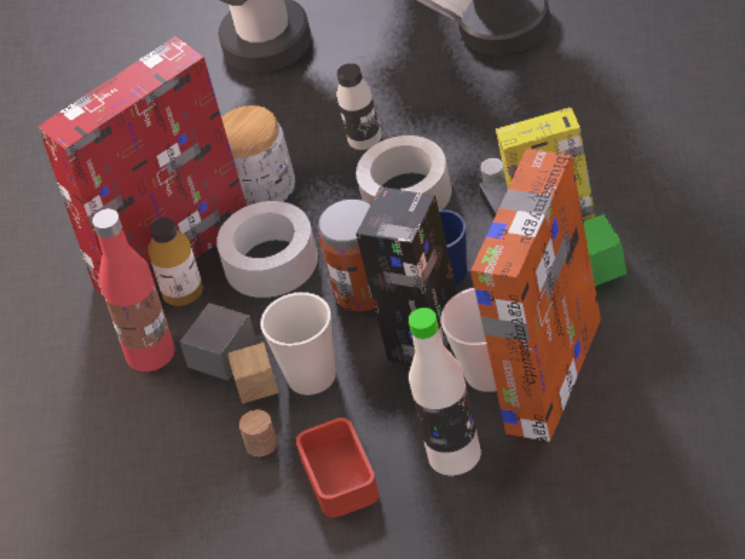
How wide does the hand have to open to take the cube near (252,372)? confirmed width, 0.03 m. No need to estimate: it's 0.03 m.
